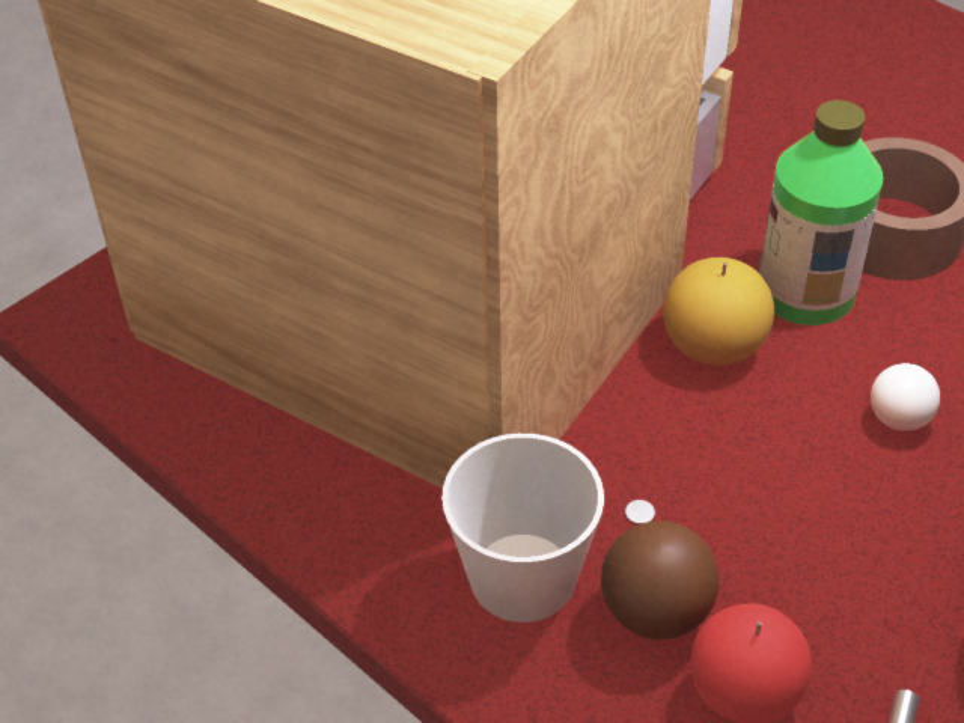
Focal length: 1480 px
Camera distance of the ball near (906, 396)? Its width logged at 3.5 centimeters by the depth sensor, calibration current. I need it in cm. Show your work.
Actual size = 3.5 cm (from the question)
Endpoints: (871, 397), (939, 397)
Apparent size = 939 - 871 = 68 px
Distance = focal length * actual size / apparent size = 1480 * 3.5 / 68 = 76.2 cm
